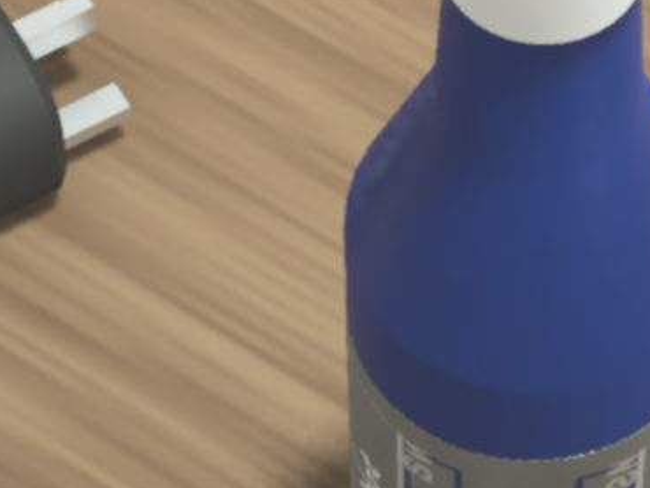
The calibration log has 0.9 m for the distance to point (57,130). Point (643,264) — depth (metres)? 0.737 m
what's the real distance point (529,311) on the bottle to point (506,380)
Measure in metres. 0.015 m
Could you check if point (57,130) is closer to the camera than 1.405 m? yep
